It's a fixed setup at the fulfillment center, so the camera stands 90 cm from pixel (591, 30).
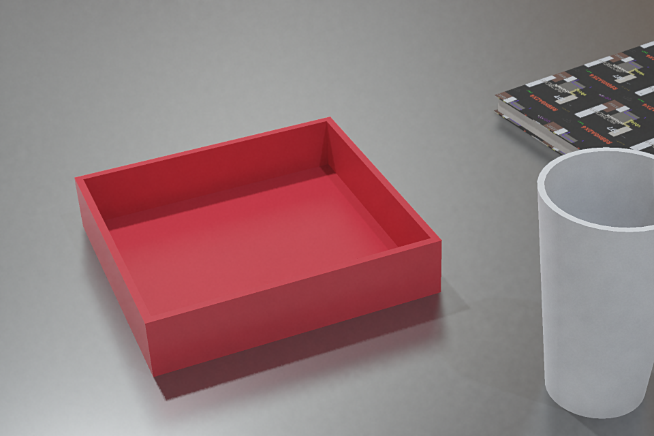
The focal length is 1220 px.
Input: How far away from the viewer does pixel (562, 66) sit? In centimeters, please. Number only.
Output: 85.4
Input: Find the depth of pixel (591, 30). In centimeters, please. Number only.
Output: 90
